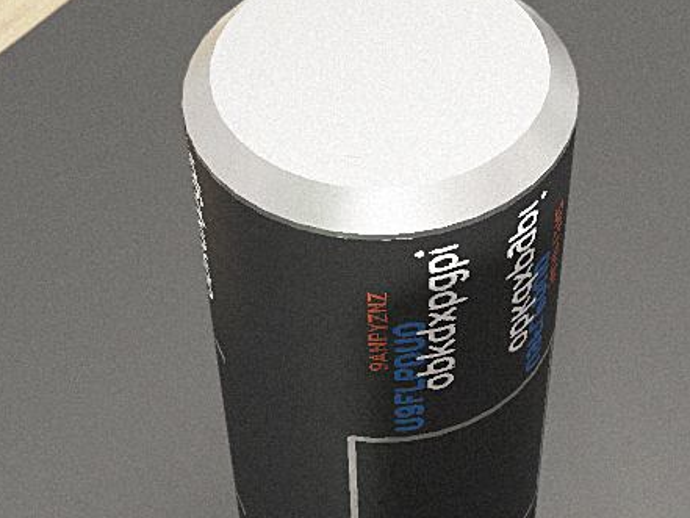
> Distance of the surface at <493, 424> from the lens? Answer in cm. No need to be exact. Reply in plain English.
The scene depth at the surface at <493, 424> is 25 cm.
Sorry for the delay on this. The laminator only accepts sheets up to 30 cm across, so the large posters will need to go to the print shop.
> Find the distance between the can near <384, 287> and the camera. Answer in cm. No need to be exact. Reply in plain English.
Measured from the camera, the can near <384, 287> is 21 cm away.
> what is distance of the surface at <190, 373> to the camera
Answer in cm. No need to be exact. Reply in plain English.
Relative to the camera, the surface at <190, 373> sits at a depth of 36 cm.
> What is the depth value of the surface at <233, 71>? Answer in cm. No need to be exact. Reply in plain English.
The camera is separated from the surface at <233, 71> by 22 cm.
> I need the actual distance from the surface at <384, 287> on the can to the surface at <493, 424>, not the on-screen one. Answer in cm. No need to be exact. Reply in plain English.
The direct distance between the surface at <384, 287> on the can and the surface at <493, 424> works out to 4 cm.
